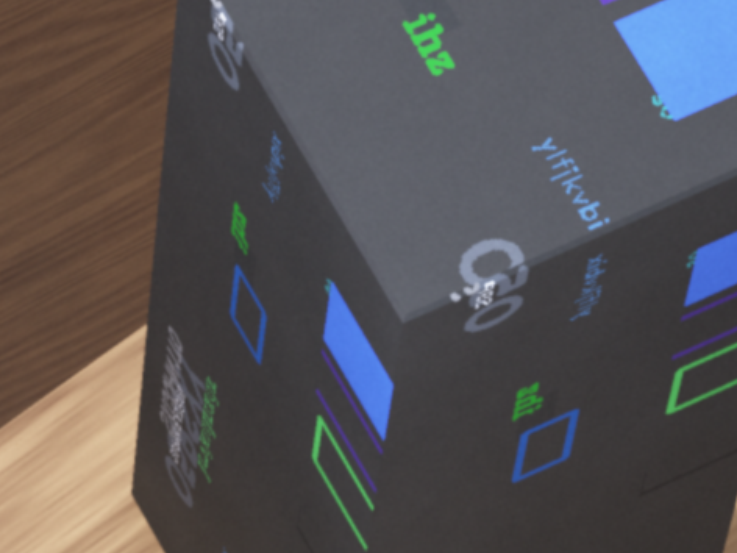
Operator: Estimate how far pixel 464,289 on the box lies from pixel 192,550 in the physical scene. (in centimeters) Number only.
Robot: 17.6
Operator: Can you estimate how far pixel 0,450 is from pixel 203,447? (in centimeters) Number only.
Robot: 7.1
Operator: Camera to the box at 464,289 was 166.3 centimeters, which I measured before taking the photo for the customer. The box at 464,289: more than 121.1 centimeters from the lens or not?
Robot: yep
